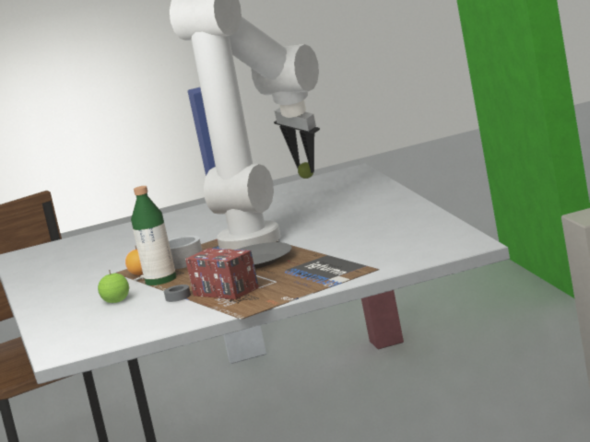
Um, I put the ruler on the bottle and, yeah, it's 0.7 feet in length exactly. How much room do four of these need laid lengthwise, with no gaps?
2.8 feet.
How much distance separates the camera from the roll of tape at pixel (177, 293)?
11.8 feet.
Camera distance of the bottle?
12.2 feet.
